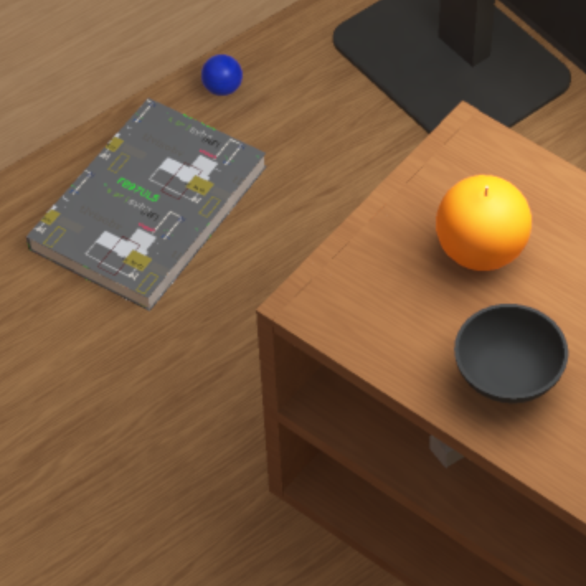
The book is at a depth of 1.89 meters.
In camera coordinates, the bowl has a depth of 1.48 meters.
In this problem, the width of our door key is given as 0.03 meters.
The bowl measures 0.09 meters across.
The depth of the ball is 1.97 meters.
